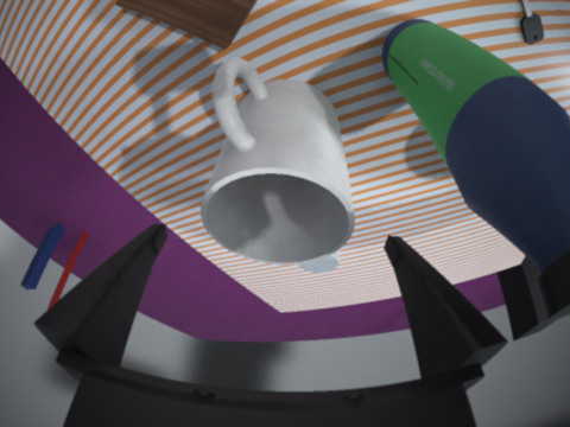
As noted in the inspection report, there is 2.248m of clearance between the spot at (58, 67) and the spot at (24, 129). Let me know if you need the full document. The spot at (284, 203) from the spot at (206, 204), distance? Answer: 0.098m.
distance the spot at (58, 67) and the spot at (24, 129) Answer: 2.248m.
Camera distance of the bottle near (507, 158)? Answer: 0.066m.
